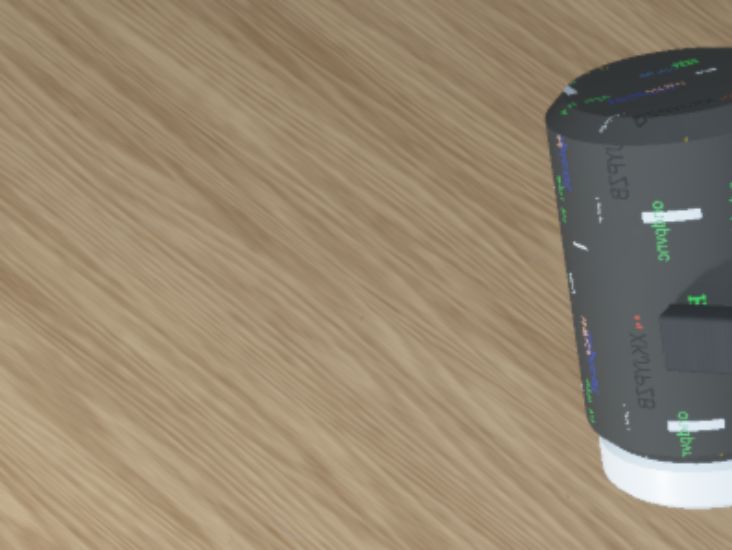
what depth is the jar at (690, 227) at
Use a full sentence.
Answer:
Relative to the camera, the jar at (690, 227) sits at a depth of 57.3 centimeters.
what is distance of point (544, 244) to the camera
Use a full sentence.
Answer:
The camera is separated from point (544, 244) by 92.8 centimeters.
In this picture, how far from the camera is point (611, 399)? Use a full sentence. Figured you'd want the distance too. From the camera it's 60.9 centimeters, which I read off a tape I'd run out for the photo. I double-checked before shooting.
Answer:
In camera coordinates, point (611, 399) has a depth of 60.9 centimeters.
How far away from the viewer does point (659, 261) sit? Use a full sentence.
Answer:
The camera sees point (659, 261) at a depth of 57.9 centimeters.
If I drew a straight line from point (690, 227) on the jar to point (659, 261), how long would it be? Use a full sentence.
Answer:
The straight-line distance between point (690, 227) on the jar and point (659, 261) is 1.3 centimeters.
